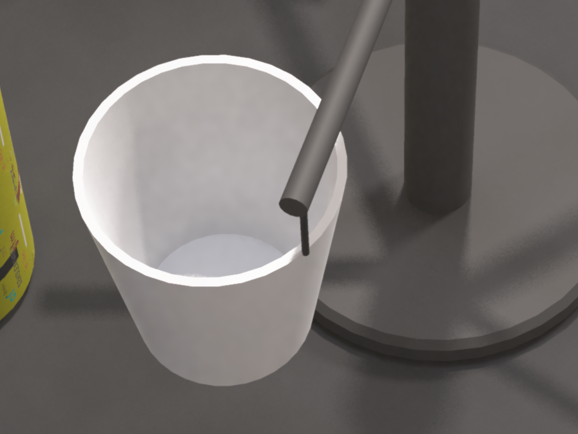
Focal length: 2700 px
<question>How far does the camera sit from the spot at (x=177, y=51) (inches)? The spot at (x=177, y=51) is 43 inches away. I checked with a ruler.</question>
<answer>43 inches.</answer>
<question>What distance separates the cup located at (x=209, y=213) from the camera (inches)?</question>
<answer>Approx. 35.5 inches.</answer>
